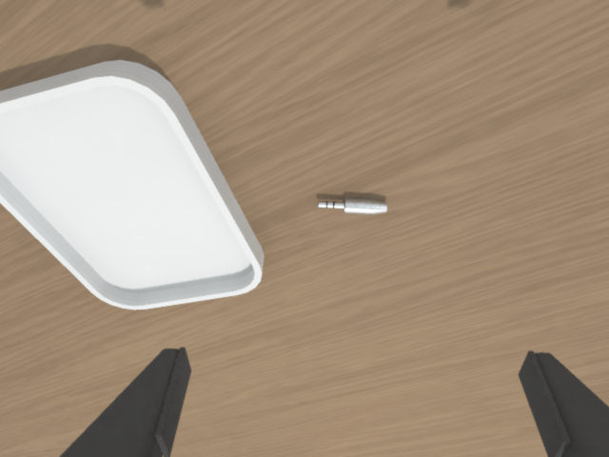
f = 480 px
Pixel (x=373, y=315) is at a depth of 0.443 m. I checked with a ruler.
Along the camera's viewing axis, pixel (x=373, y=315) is 0.443 m out.
